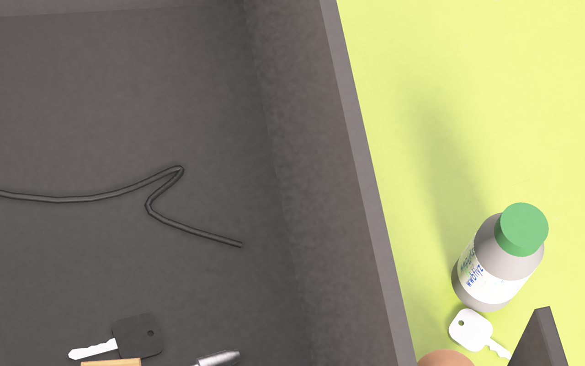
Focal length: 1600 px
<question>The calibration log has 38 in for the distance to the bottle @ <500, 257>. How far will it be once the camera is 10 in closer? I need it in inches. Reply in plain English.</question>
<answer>That would be 28 in.</answer>
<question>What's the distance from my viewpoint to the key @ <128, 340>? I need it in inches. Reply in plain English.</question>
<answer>The depth is 38 in.</answer>
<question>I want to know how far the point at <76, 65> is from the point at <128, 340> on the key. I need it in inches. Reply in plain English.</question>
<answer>It comes to 7.7 in.</answer>
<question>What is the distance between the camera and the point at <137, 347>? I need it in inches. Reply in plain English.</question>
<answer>The camera is 38 in from the point at <137, 347>.</answer>
